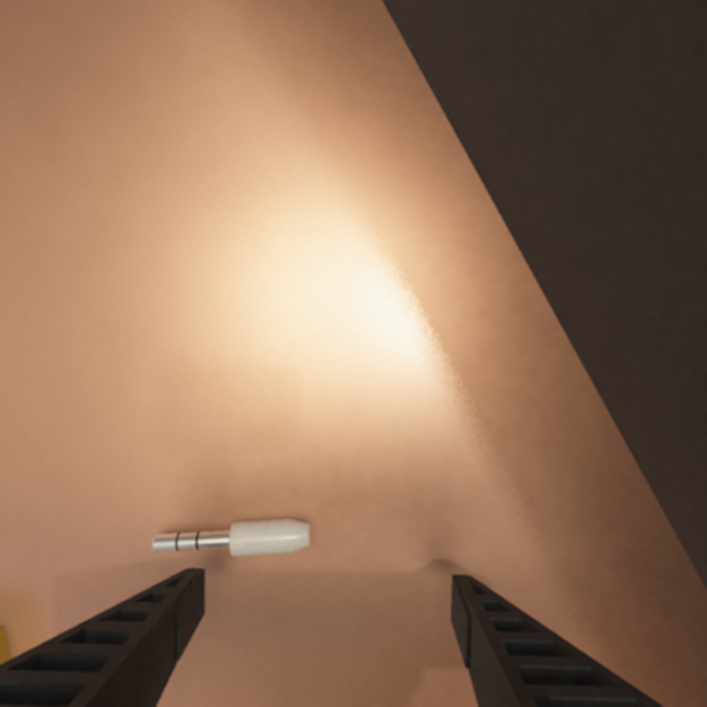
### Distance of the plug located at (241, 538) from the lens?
17.8cm

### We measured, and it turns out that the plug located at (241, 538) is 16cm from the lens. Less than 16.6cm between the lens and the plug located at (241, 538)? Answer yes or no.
yes

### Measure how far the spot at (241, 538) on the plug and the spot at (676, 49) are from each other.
16.3cm

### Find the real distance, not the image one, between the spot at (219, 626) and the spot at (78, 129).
18cm

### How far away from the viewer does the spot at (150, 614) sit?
12.4cm

